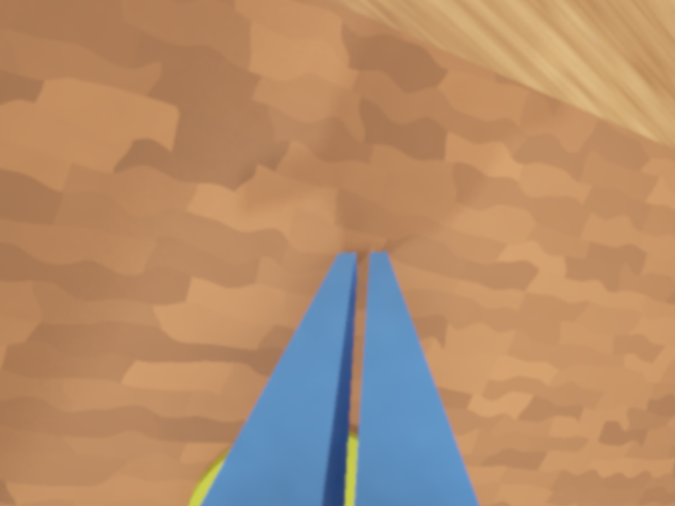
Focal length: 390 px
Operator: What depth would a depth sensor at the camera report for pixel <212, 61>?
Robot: about 12cm
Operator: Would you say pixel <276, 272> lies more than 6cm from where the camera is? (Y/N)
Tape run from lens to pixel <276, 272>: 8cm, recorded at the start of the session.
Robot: Y
